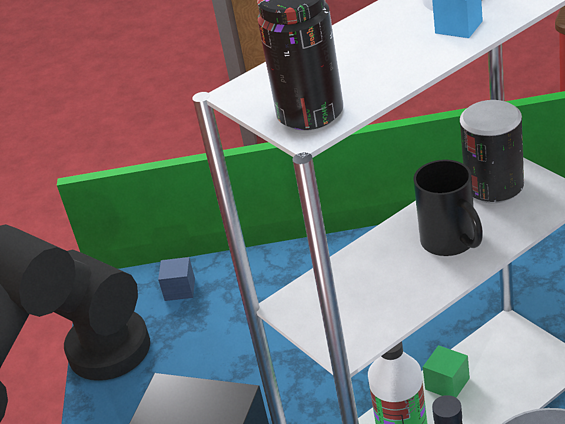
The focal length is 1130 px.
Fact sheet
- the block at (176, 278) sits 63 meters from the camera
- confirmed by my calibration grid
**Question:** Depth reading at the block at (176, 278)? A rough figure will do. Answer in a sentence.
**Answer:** 63 meters can't be right. It looks like about 1.8 meters.

